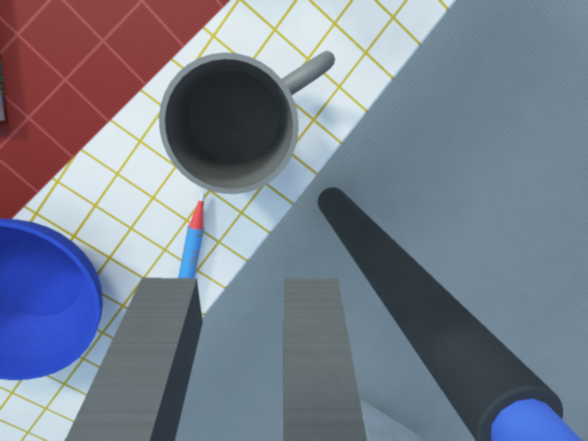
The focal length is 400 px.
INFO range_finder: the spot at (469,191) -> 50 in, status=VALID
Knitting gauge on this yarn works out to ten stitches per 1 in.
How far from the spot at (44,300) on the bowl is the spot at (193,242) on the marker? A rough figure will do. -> 5 in
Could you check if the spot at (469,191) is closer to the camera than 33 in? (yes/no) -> No
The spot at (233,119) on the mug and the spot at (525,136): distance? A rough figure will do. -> 49 in
